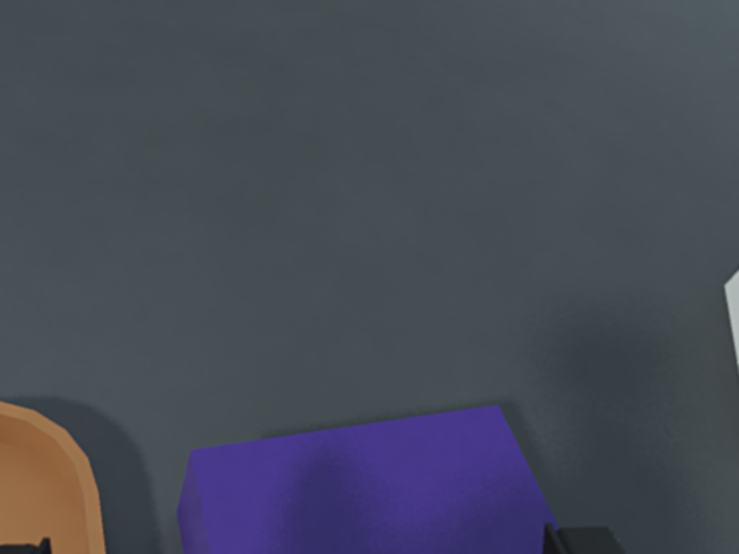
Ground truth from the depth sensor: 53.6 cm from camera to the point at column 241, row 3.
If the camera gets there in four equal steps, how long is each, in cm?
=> 13.4 cm.
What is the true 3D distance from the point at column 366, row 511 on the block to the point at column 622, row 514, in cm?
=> About 14.3 cm.
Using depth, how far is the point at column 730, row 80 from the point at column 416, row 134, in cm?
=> About 39.3 cm.
